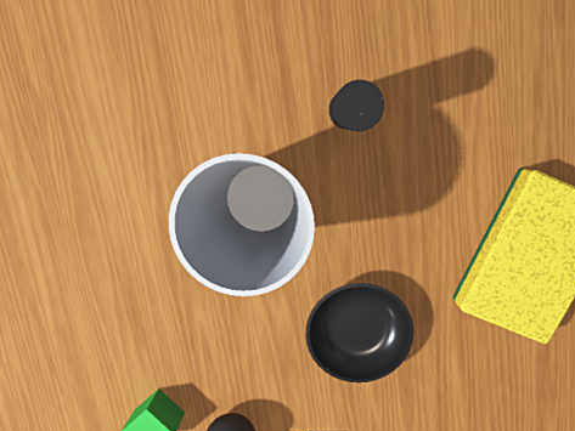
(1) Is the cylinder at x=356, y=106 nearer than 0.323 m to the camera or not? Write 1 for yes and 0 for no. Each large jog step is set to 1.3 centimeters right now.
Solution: 1
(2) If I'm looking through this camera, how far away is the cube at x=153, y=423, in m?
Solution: Approx. 0.372 m.
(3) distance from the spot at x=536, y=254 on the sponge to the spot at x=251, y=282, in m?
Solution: Approx. 0.211 m.
